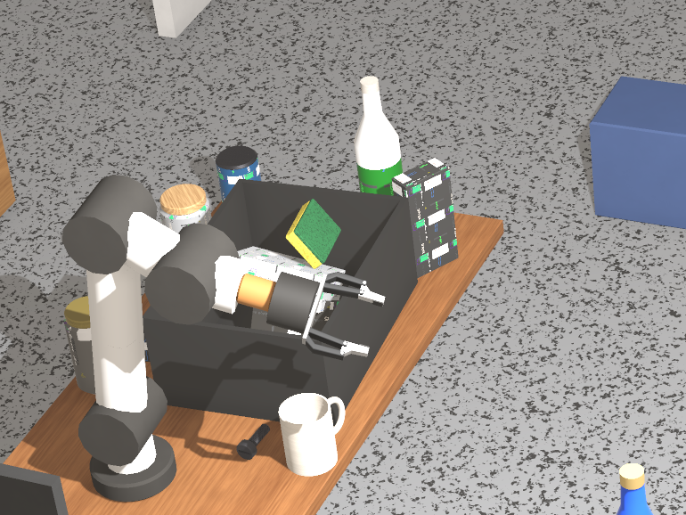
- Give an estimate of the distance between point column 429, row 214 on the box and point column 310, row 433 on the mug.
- They're about 0.55 m apart.
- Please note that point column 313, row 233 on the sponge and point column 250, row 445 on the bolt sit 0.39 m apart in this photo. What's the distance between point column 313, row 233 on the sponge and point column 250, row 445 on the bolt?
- 0.39 m, going by the figure you gave.
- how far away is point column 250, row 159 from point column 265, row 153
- It comes to 1.41 m.
